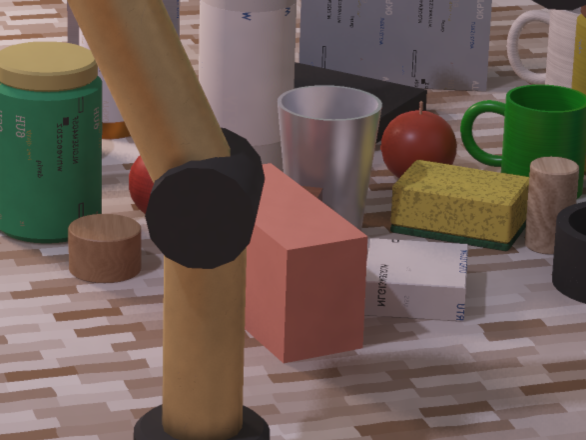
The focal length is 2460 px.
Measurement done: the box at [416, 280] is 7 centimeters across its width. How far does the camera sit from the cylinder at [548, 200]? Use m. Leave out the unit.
1.85
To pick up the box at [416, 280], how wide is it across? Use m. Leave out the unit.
0.07
